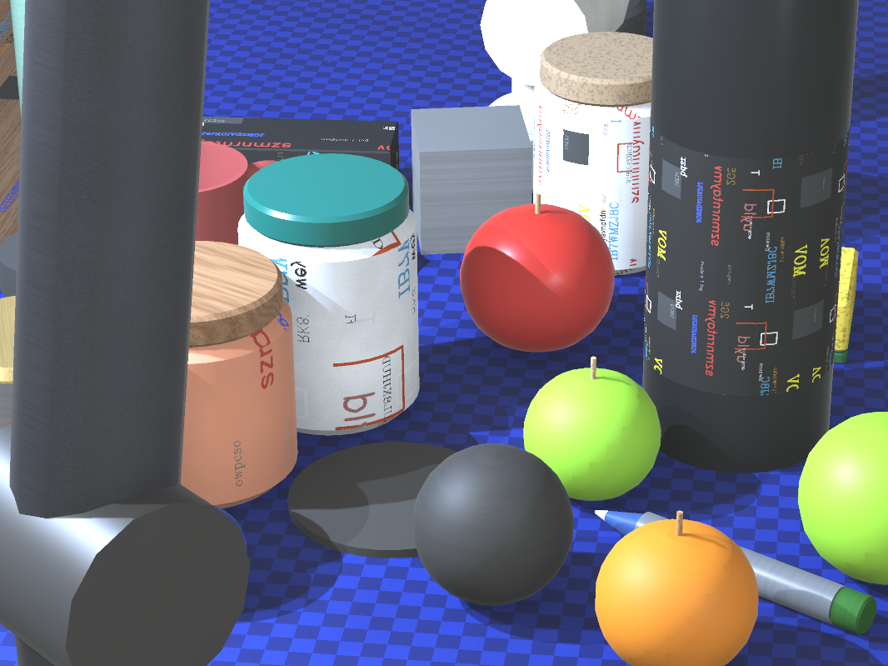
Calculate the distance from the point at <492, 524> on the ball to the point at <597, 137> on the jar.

33.2 centimetres.

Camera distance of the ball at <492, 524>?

100.4 centimetres.

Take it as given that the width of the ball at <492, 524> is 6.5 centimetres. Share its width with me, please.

6.5 centimetres.

